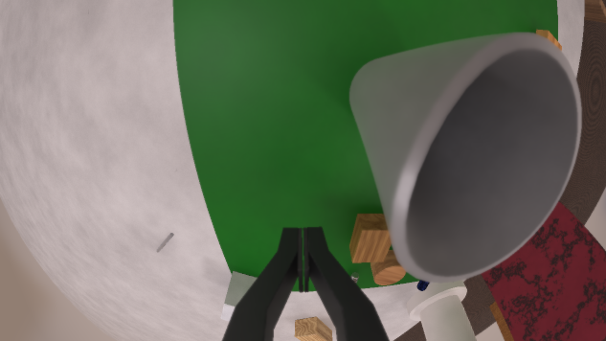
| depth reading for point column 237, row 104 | 0.13m |
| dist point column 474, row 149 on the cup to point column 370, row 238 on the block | 0.102m |
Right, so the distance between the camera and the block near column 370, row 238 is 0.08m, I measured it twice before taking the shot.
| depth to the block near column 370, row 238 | 0.08m |
